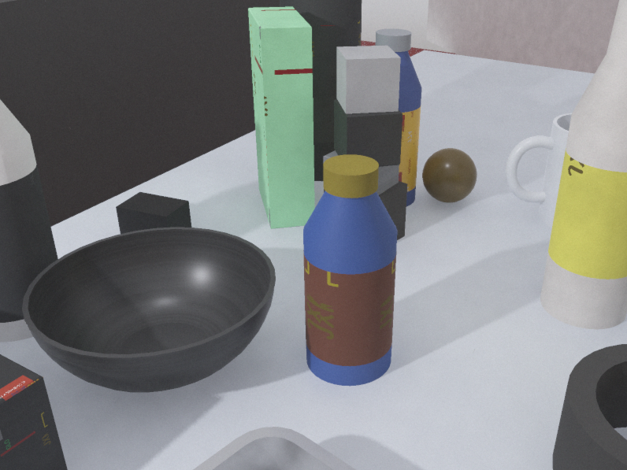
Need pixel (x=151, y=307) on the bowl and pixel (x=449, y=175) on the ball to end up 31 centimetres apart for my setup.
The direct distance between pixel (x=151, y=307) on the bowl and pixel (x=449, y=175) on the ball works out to 28 centimetres.
